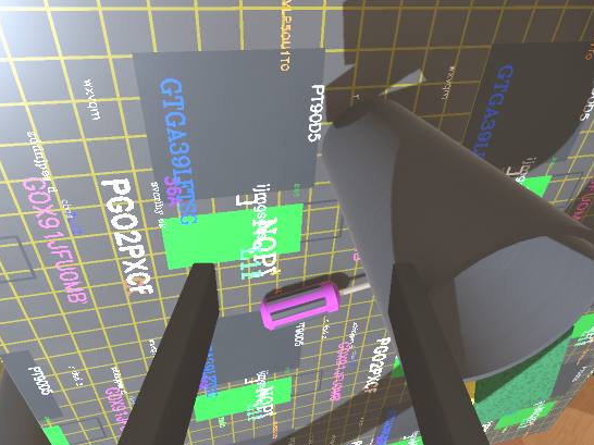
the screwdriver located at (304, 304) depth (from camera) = 25.7 cm.
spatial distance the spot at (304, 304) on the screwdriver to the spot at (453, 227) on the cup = 14.8 cm.
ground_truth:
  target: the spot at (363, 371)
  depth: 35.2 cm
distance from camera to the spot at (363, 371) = 35.2 cm.
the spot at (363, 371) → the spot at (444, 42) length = 25.4 cm.
